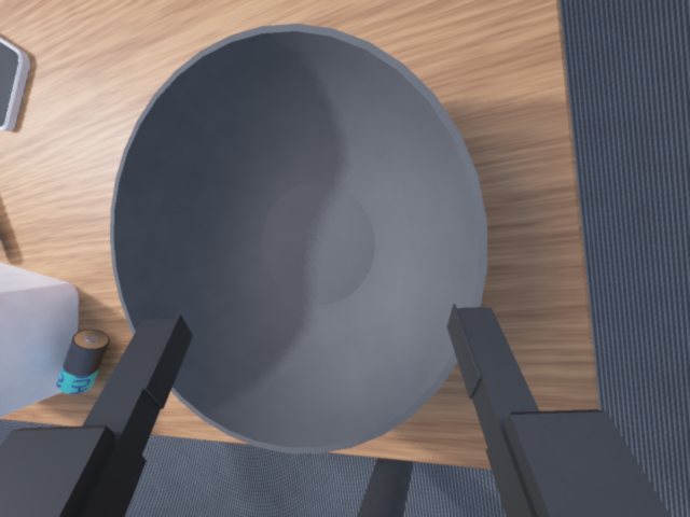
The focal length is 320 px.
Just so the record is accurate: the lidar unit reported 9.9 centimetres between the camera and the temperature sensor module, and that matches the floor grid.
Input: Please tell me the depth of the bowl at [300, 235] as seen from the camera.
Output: 21.4 centimetres
